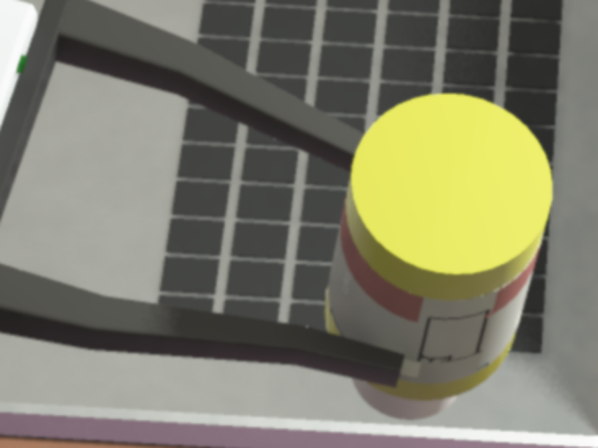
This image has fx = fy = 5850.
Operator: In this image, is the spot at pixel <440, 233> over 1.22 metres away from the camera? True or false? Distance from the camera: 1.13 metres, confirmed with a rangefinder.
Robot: false
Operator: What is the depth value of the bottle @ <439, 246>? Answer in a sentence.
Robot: The bottle @ <439, 246> is at a depth of 1.13 metres.
